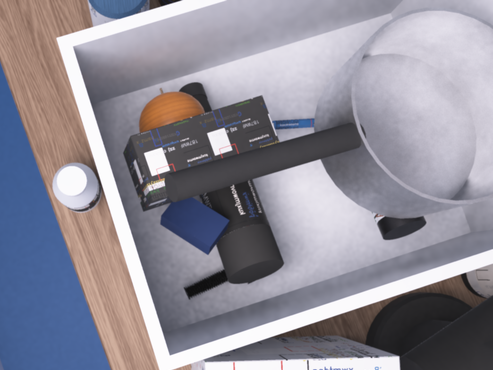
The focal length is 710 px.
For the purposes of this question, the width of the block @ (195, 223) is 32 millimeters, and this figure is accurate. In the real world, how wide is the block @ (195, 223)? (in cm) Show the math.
True span ≈ 3.2 cm (as stated)
There's nothing to calculate: the width is 3.2 cm.
